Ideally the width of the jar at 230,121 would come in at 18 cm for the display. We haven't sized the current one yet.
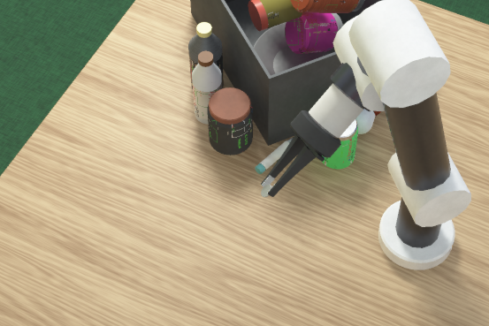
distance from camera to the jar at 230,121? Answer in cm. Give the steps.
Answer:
Real size ≈ 8.7 cm
Edge pixels: (208, 121), (252, 121)
Apparent size = 252 - 208 = 44 px
Focal length ≈ 1050 px
Depth = focal length * real size / apparent size = 1050 * 8.7 / 44 = 207.6 cm
